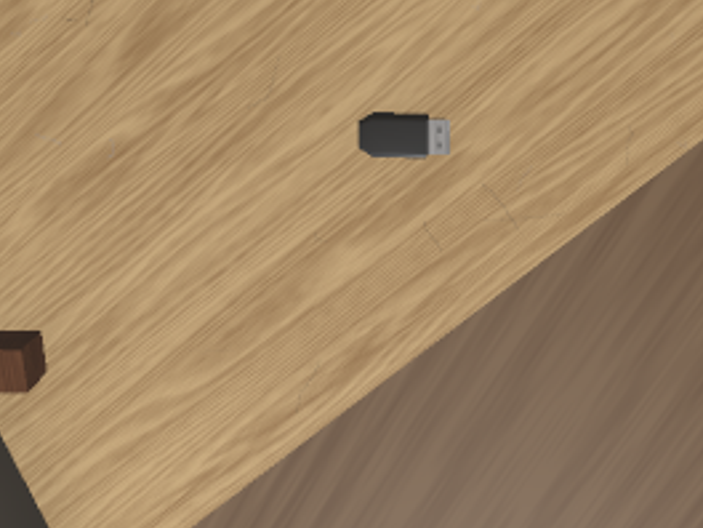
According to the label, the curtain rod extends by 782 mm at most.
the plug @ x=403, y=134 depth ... 370 mm.
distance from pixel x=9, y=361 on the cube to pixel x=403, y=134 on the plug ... 190 mm.
